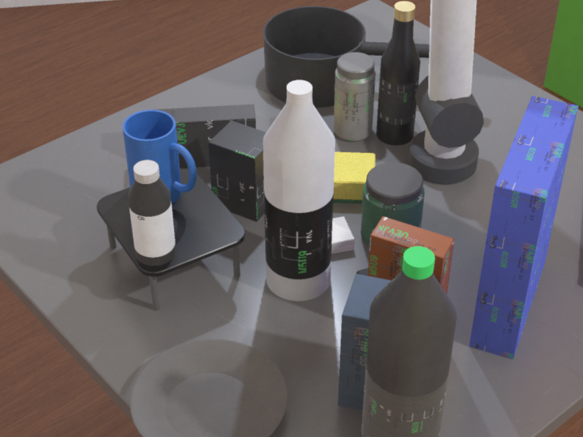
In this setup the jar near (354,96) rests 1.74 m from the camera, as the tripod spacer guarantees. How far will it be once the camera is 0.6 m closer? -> 1.14 m
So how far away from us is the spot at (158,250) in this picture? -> 1.43 m
